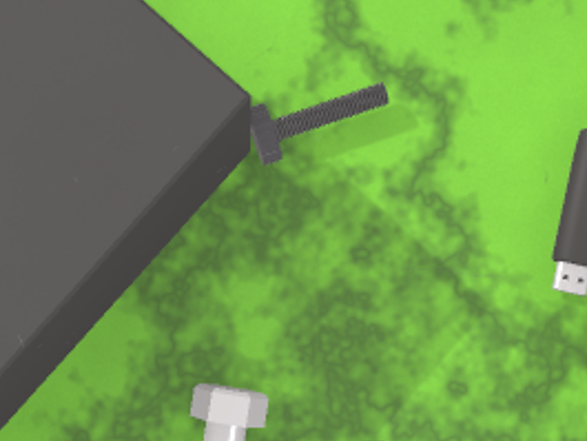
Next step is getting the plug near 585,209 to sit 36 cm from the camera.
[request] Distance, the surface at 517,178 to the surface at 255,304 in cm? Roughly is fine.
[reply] Approx. 7 cm.
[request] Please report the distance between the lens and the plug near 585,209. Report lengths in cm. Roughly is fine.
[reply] Approx. 26 cm.
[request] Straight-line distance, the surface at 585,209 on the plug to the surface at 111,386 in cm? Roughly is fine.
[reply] Approx. 12 cm.
